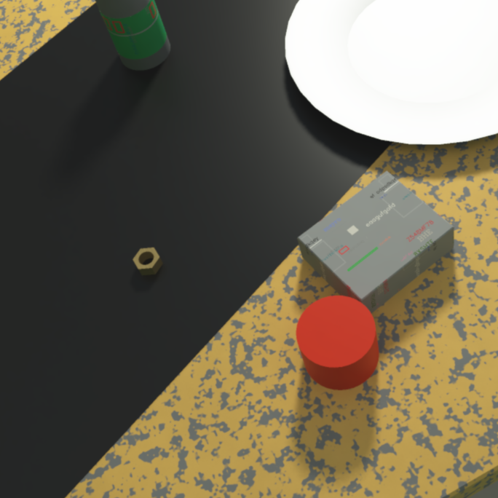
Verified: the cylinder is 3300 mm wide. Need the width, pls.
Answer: It looks closer to 53 mm, so I'd double-check that 3300 mm.
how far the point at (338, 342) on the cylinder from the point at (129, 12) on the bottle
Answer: 369 mm.
